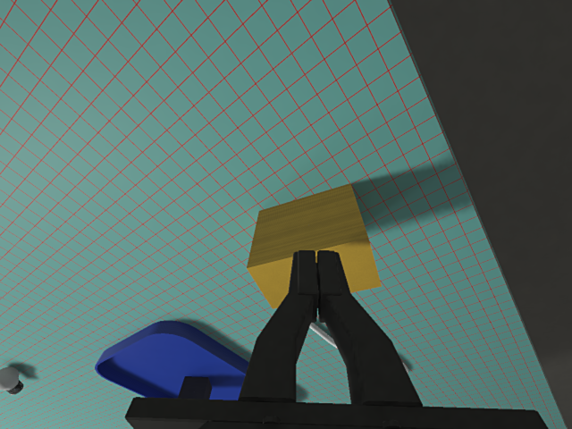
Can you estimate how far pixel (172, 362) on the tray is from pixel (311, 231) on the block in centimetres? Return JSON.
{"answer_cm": 32.9}

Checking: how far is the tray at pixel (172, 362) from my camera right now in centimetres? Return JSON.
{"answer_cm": 37.9}

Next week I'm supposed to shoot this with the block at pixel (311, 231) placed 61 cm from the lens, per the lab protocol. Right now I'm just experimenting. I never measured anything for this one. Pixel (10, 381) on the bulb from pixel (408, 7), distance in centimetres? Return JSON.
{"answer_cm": 117.6}

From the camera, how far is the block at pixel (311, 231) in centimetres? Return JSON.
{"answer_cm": 18.2}

